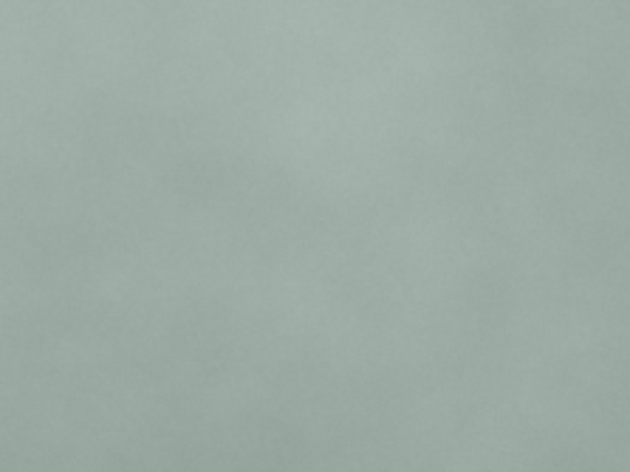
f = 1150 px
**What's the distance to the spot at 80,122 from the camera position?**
Somewhere near 19.7 cm.

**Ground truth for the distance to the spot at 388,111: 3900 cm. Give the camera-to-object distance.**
I think there's been a mix-up: it looks like 20.1 cm, not 3900 cm.

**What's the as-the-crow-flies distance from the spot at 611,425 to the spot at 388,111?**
It's about 7.2 cm.

